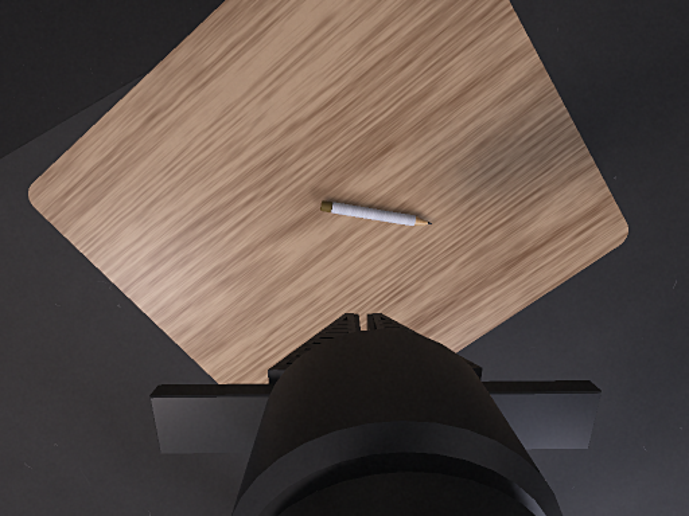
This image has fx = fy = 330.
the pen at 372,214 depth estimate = 10.5 inches.
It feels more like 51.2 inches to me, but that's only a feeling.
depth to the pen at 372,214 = 10.5 inches.
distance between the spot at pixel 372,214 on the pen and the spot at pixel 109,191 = 8.2 inches.
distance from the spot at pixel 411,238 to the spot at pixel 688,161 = 9.2 inches.
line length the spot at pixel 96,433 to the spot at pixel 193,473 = 4 inches.
